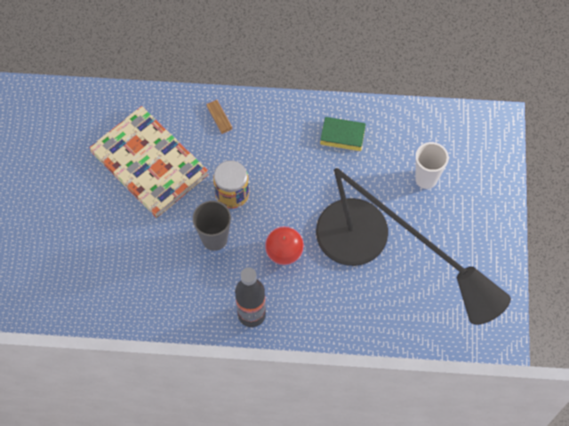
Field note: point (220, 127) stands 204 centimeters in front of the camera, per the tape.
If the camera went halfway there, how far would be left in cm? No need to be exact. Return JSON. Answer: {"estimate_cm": 102}
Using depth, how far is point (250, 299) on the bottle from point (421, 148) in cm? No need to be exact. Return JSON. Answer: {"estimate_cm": 41}
